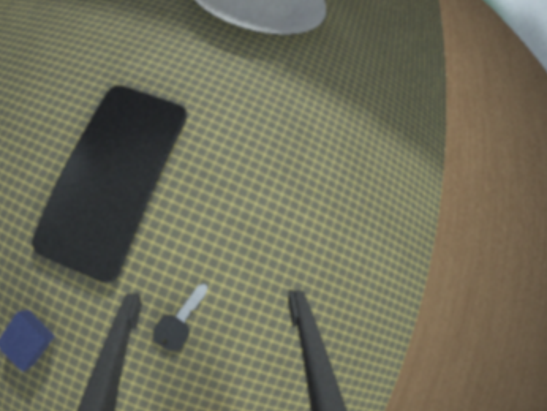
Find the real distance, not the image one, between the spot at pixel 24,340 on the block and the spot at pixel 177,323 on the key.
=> 11 cm
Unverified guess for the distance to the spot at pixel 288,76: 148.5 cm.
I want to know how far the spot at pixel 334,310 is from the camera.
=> 23.8 cm
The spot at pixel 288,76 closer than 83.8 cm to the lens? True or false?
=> true
